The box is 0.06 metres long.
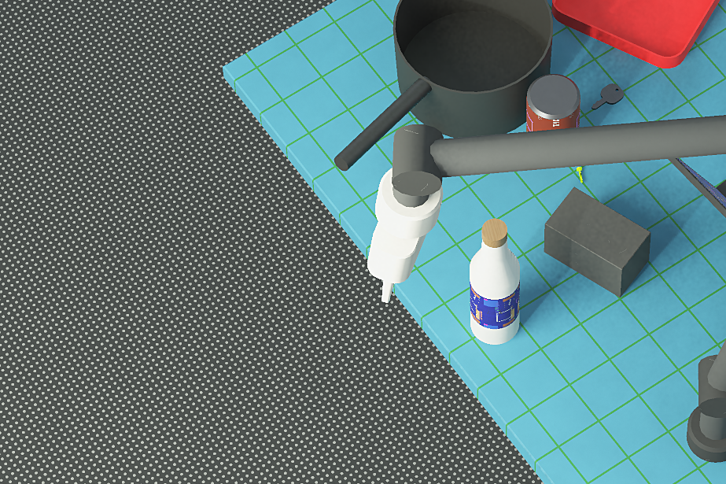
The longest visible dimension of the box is 0.06 metres.
